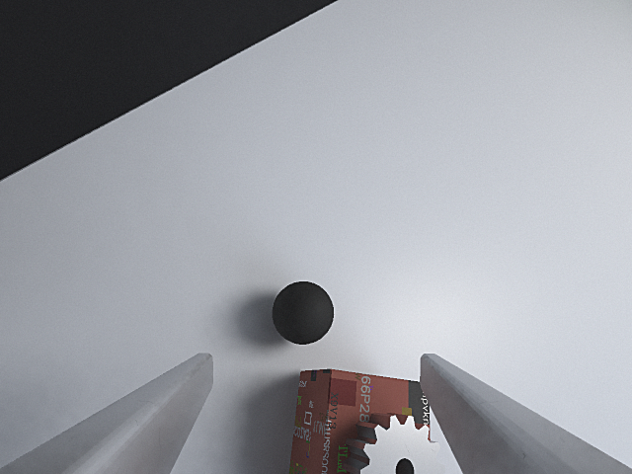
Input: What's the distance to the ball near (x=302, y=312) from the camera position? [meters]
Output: Its depth is about 0.226 metres.
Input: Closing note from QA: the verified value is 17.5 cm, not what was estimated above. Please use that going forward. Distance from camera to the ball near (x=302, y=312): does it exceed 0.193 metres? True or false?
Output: false
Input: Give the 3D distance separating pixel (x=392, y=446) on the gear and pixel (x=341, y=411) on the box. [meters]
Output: Straight line: 0.025 metres.
